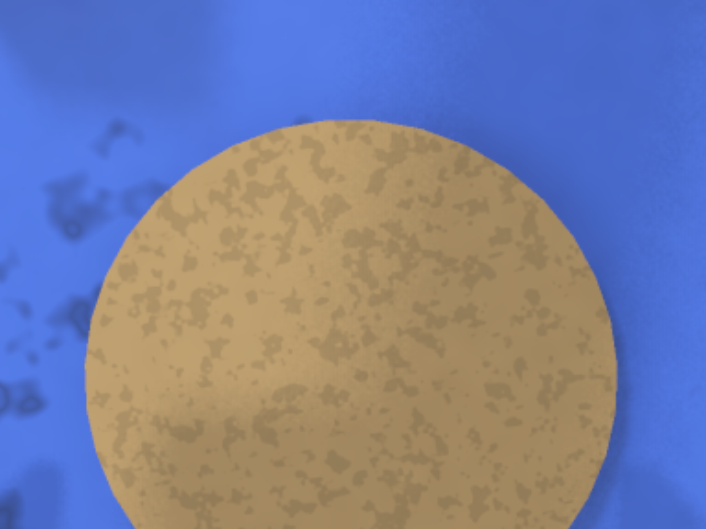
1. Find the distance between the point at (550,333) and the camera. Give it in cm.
20.2cm
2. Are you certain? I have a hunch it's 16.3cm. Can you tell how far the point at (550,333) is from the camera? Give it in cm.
20.2cm
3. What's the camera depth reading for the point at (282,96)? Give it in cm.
20cm
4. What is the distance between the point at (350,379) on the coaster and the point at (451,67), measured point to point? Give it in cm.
6.2cm
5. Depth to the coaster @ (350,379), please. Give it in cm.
20.4cm
